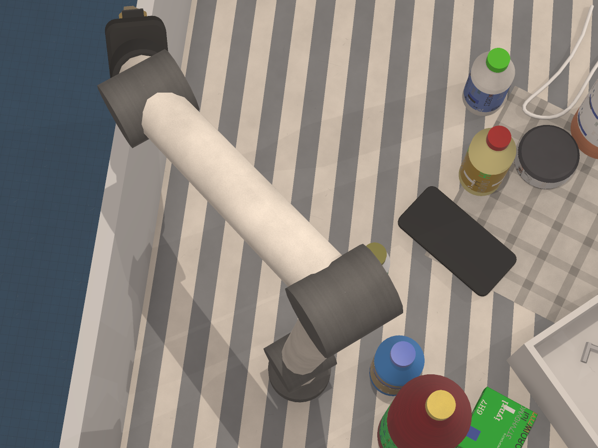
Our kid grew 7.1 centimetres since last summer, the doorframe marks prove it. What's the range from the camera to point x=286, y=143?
~159 centimetres.
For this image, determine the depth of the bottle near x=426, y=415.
~119.8 centimetres.
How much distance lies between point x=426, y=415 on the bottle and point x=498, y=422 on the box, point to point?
~28.8 centimetres.
